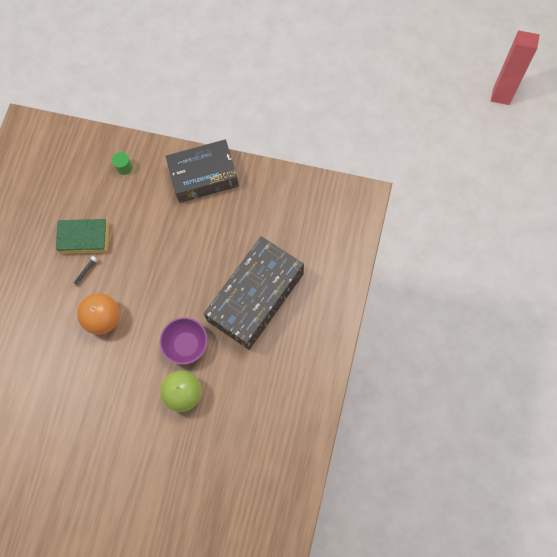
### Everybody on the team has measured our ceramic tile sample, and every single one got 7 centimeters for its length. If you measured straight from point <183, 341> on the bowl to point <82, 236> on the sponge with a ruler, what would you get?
About 28 centimeters.

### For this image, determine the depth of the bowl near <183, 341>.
About 135 centimeters.

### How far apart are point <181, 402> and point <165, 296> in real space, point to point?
About 22 centimeters.

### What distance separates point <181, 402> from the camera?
About 126 centimeters.

